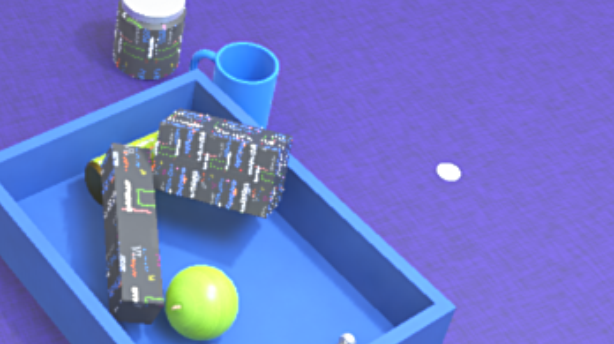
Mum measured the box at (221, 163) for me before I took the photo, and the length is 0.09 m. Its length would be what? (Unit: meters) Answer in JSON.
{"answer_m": 0.09}
